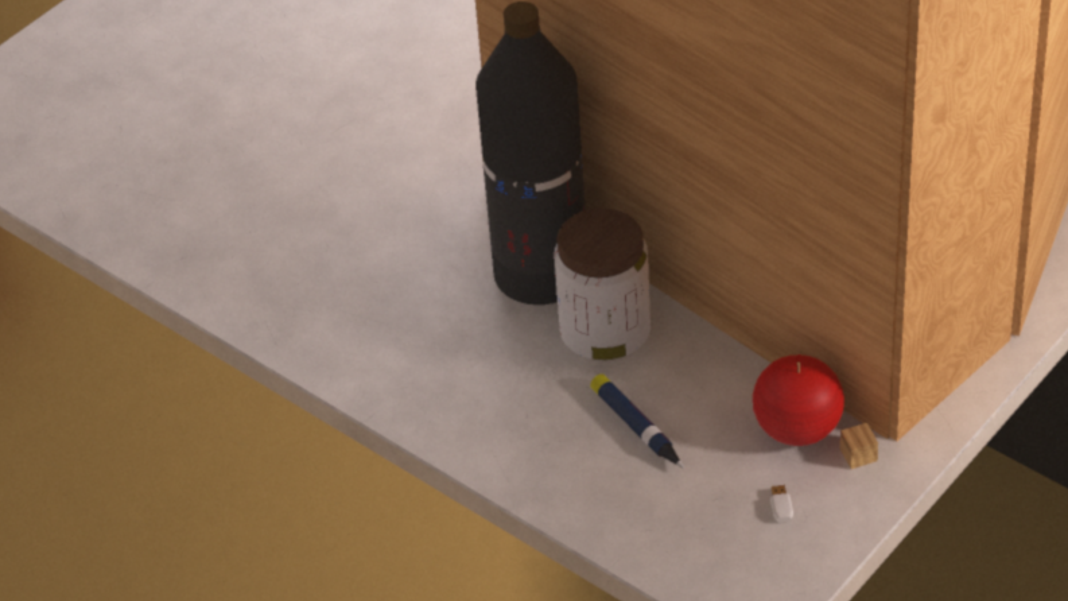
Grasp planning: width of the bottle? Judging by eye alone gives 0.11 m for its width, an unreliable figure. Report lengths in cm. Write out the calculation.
Depth ~ 237.5 cm
Endpoints: (483, 156), (581, 149)
Apparent size = sqrt((581 - 483)**2 + (156 - 149)**2) = 98 px
Focal length ~ 2730 px
Actual size = depth * apparent size / focal length = 237.5 * 98 / 2730 = 8.5 cm
